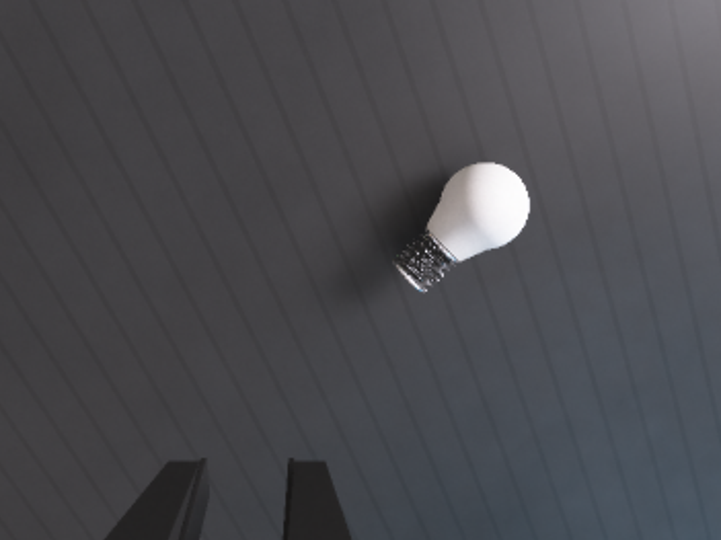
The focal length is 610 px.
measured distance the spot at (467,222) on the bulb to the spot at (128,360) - 13.9 centimeters
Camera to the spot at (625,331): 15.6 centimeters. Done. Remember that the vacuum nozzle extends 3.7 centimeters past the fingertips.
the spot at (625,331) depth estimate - 15.6 centimeters
